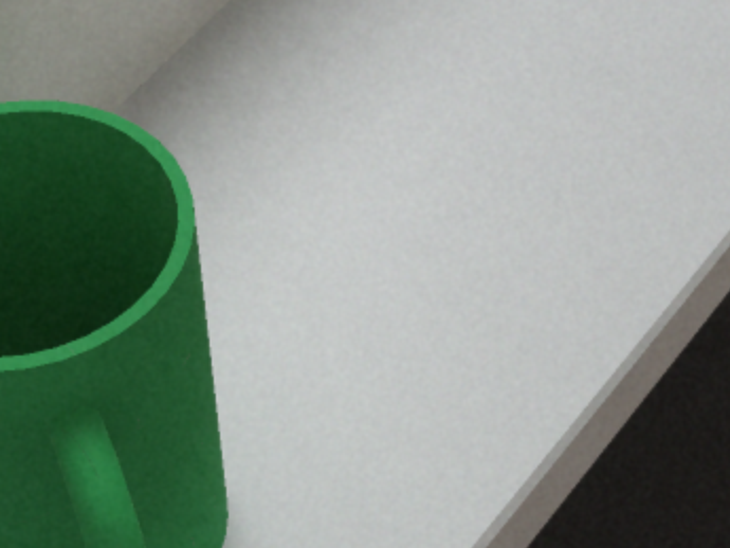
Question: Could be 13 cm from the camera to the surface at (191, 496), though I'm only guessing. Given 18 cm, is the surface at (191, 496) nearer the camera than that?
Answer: Nope

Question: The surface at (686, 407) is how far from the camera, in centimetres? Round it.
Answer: 104 cm

